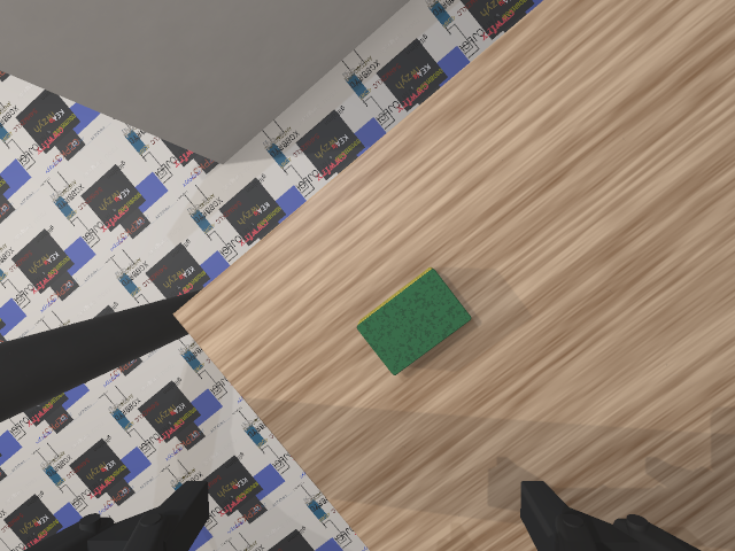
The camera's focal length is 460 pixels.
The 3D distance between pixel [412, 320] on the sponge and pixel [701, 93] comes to 331 millimeters.
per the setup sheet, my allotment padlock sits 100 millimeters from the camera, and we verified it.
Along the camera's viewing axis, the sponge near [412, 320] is 413 millimeters out.
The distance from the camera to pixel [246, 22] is 768 millimeters.
